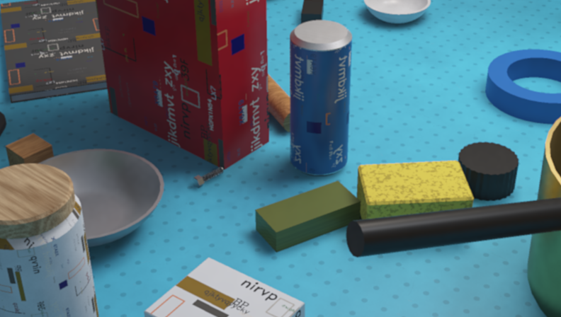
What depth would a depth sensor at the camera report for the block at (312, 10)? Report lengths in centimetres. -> It's about 109.1cm away.
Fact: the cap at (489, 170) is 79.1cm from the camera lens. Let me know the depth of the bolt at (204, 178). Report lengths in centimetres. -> The depth is 82.3cm.
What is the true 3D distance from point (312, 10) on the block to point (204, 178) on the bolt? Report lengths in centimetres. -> Straight line: 34.7cm.
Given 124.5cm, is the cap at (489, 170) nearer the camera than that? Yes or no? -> yes
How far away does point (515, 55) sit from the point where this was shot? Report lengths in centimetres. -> 97.5cm.
